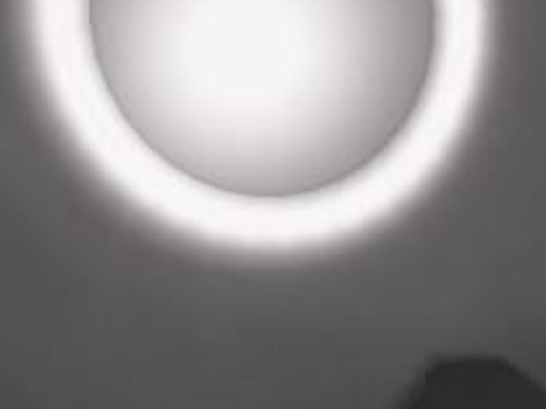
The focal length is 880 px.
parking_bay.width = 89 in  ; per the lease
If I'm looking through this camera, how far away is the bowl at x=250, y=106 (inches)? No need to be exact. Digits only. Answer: 5
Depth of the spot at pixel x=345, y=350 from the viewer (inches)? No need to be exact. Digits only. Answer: 5
